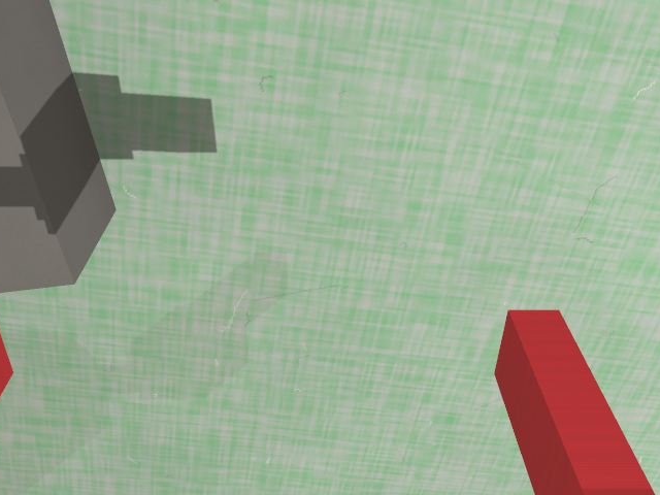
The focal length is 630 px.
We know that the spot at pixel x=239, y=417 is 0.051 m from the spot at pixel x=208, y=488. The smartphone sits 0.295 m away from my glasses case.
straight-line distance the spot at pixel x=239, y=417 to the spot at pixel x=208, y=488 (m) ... 0.051
